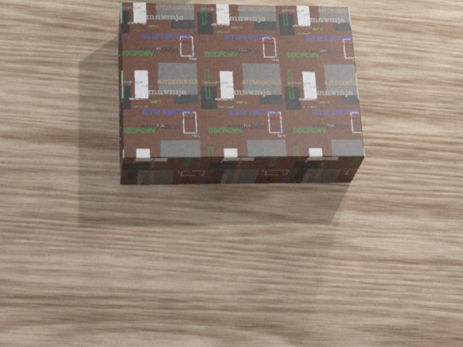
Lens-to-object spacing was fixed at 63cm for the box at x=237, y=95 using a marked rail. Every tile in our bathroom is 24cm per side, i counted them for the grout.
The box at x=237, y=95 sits 63cm from the camera.
